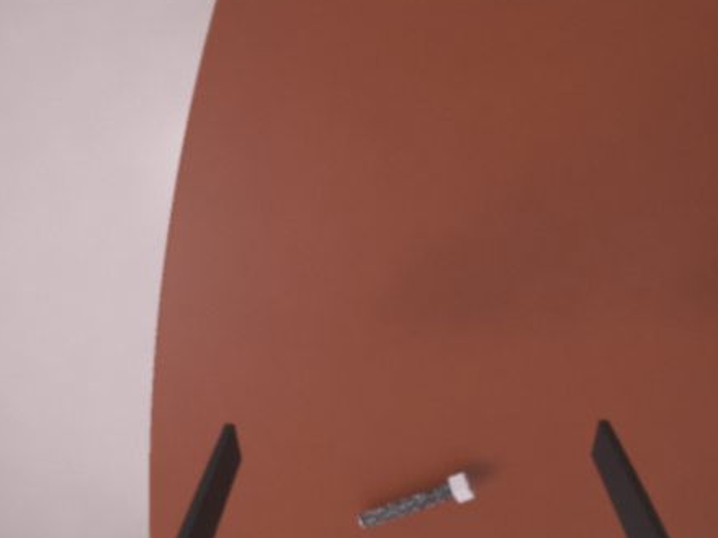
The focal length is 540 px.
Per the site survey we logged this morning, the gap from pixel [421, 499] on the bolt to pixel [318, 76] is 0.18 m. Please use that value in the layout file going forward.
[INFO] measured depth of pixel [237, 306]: 0.21 m
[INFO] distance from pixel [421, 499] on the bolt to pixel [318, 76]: 0.18 m
